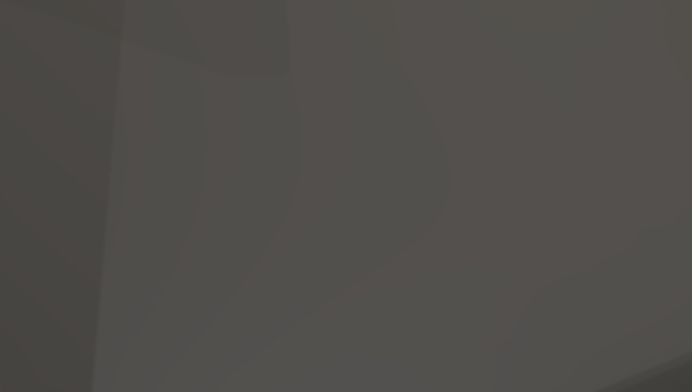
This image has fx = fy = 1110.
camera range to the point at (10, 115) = 0.21 metres
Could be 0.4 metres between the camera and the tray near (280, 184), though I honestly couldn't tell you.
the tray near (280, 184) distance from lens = 0.2 metres
